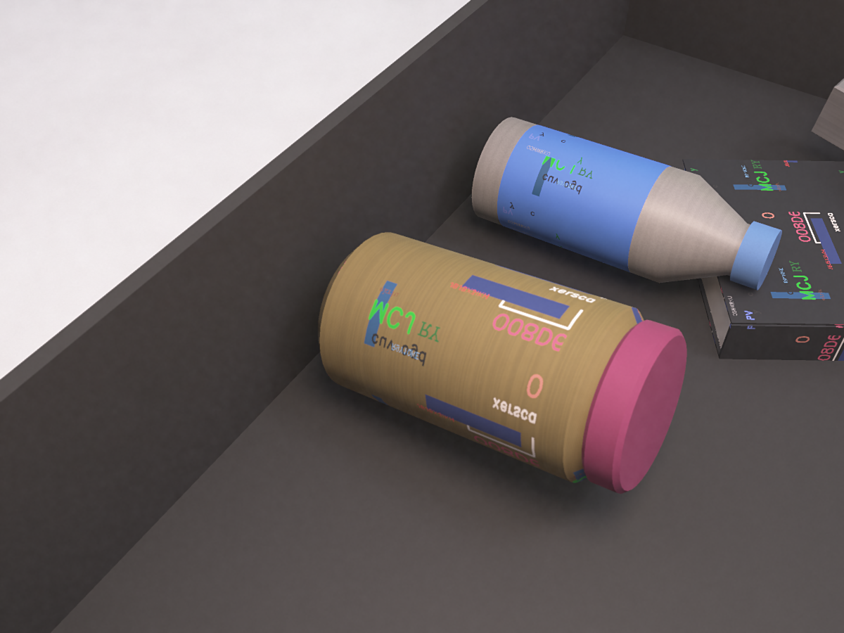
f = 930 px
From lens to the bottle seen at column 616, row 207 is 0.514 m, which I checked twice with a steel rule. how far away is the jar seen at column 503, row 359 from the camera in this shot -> roughly 0.399 m
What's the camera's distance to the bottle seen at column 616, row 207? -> 0.514 m
